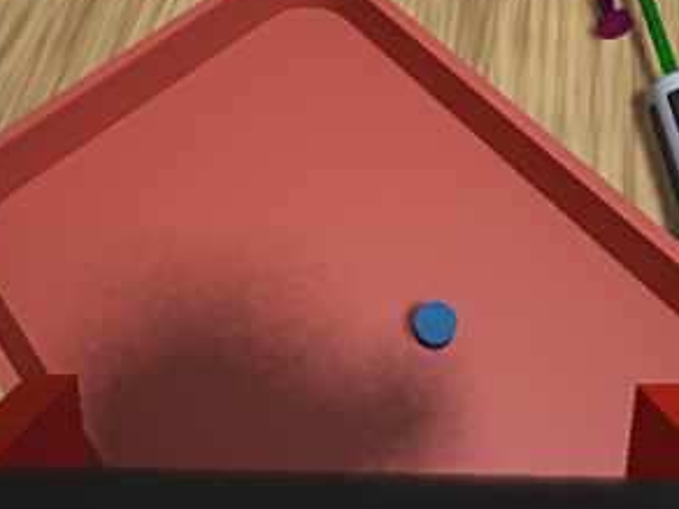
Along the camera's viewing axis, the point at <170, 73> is 0.263 m out.
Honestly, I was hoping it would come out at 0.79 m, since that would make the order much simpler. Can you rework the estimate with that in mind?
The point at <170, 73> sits 0.263 m from the camera.
